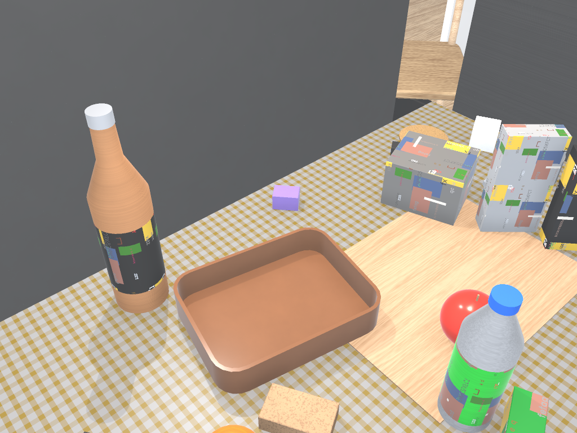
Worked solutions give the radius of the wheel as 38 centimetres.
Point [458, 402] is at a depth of 62 centimetres.
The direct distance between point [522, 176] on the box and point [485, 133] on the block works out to 26 centimetres.
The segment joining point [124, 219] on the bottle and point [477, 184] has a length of 65 centimetres.
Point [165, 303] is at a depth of 80 centimetres.
